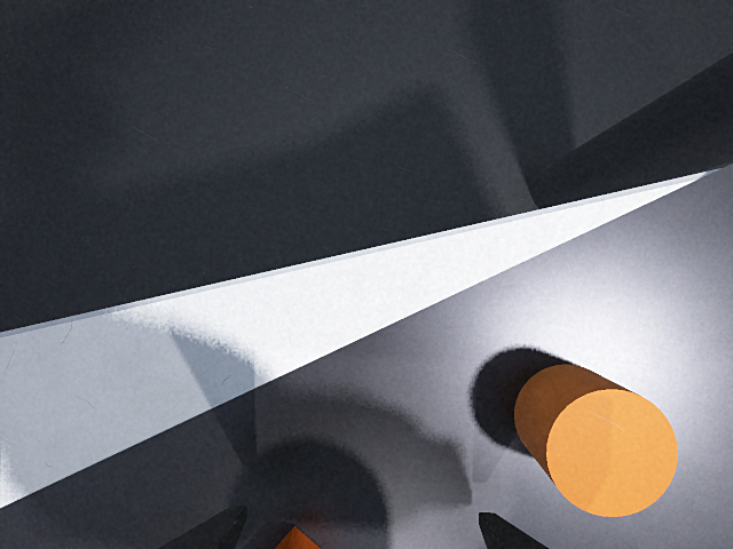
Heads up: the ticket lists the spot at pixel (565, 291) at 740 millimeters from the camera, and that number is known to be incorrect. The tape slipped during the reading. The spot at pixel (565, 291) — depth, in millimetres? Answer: 158 millimeters
